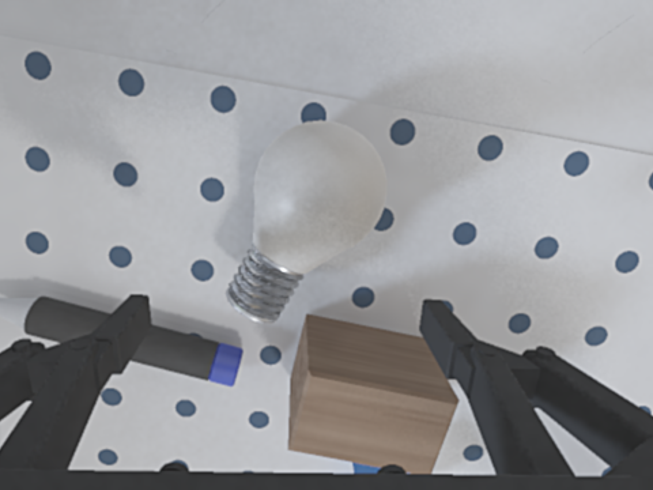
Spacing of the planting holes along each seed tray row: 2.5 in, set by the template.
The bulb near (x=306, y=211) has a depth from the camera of 5.6 in.
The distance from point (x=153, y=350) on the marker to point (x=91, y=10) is 5.8 in.
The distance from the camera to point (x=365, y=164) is 5.7 in.
